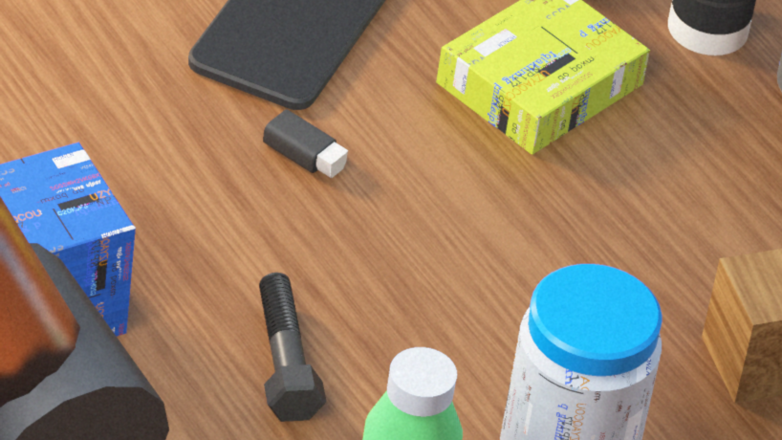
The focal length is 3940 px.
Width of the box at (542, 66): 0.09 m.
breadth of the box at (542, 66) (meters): 0.09
